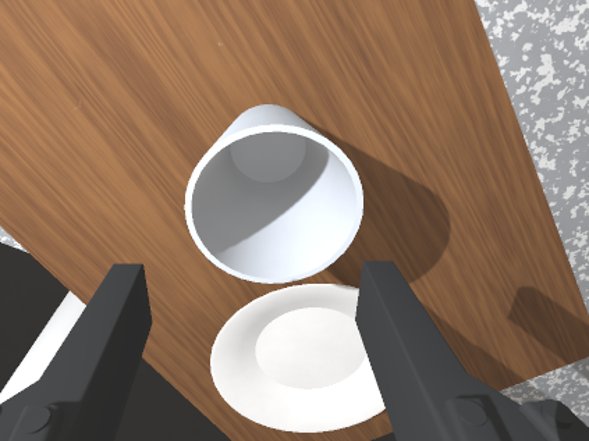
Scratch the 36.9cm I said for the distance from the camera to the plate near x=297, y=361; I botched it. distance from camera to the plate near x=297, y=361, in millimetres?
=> 357mm.
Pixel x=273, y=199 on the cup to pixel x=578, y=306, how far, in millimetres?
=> 287mm.
